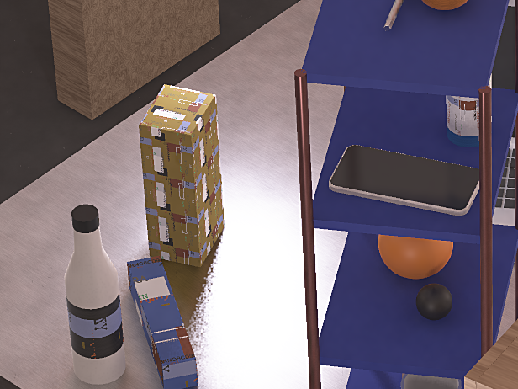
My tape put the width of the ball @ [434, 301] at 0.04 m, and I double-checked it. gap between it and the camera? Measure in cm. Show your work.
Real span ≈ 4.0 cm (as stated)
Opposite edges: (416, 301), (451, 301)
Apparent span = 451 - 416 = 35 px
Focal length ≈ 3930 px
Distance = focal length * real span / apparent span = 3930 * 4.0 / 35 = 449.1 cm
